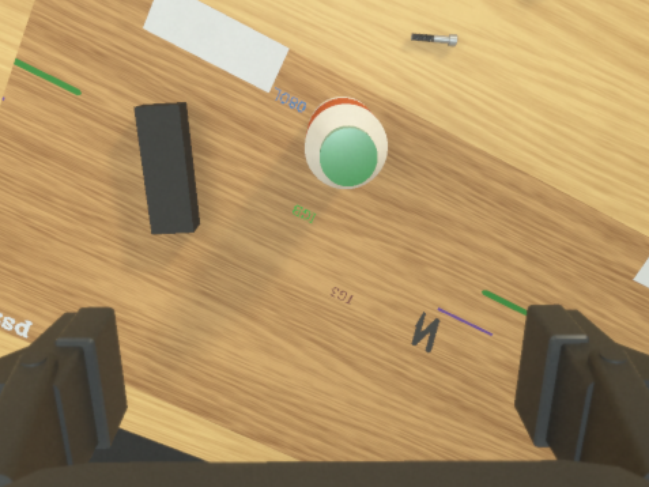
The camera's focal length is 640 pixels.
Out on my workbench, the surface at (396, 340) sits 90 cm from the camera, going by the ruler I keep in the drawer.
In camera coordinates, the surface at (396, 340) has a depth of 90 cm.
